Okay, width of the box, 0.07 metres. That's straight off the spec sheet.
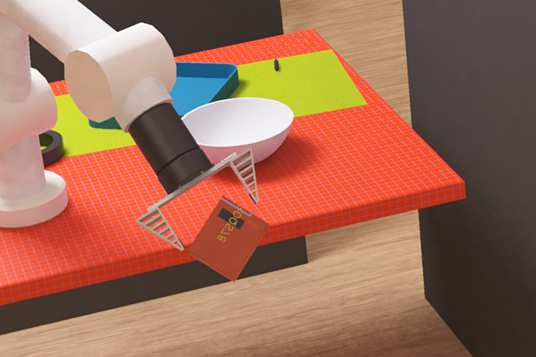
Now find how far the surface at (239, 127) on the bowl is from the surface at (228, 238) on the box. 0.53 metres.
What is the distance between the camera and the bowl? 2.72 metres.
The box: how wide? 0.07 metres.
